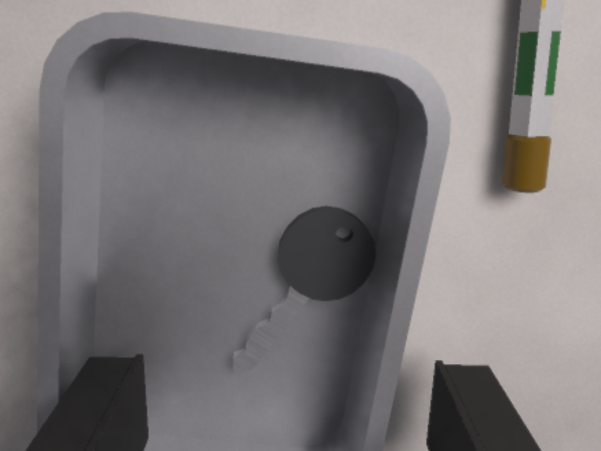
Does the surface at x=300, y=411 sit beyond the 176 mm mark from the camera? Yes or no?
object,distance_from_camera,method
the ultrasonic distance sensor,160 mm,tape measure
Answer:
no
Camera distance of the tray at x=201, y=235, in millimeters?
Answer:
about 117 mm
